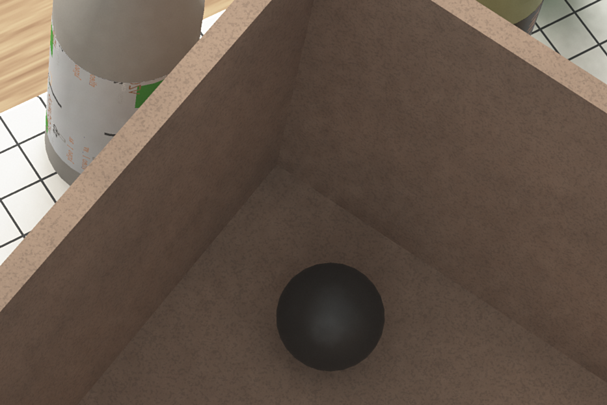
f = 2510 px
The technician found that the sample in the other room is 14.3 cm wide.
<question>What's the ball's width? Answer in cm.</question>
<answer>around 4.2 cm</answer>
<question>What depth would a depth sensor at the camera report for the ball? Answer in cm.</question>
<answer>around 96.7 cm</answer>
